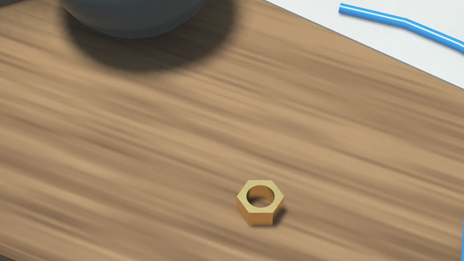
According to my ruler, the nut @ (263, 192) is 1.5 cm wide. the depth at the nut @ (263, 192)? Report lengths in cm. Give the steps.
Real size ≈ 1.5 cm (your figure)
Endpoints: (236, 202), (283, 202)
Size in the image = 283 − 236 = 47 px
Focal length ≈ 1070 px
Depth = focal length × real size ÷ size in the image = 1070 × 1.5 ÷ 47 = 34.1 cm
